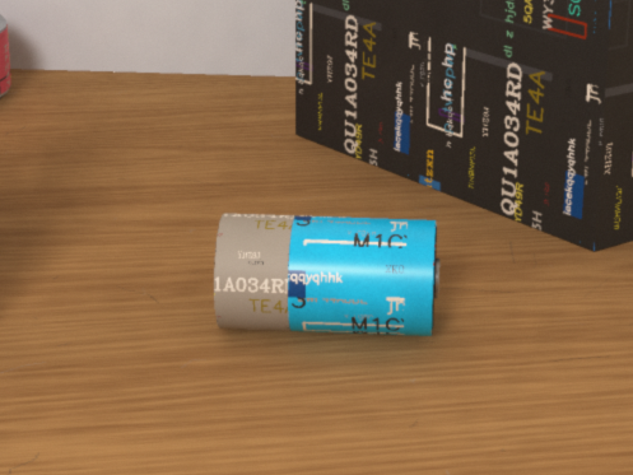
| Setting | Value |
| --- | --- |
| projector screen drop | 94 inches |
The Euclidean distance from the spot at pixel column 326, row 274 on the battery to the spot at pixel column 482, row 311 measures 2 inches.
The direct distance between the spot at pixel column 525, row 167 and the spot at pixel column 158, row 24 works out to 10 inches.
